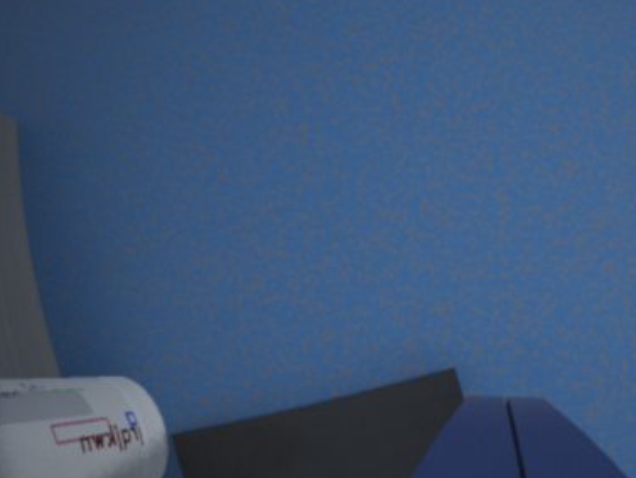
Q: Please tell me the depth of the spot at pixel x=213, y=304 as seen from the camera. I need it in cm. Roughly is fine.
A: roughly 18 centimeters
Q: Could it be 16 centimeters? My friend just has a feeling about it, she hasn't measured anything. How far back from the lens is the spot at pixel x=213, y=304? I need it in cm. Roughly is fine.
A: roughly 18 centimeters
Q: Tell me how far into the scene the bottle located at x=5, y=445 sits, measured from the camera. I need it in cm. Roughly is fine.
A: roughly 11 centimeters
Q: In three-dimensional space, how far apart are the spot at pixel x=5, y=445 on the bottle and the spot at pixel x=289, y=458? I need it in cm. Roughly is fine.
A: roughly 9 centimeters
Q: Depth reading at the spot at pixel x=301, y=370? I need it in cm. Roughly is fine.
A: roughly 16 centimeters
